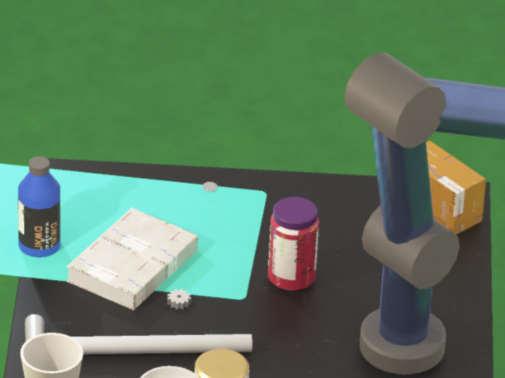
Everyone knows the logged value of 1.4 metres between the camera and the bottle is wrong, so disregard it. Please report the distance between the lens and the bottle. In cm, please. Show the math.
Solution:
Actual size: about 6.1 cm
Edges: (18, 207), (60, 207)
Size in the image = 60 - 18 = 42 px
Focal length: about 3450 px
Depth = focal length * actual size / size in the image = 3450 * 6.1 / 42 = 501.1 cm
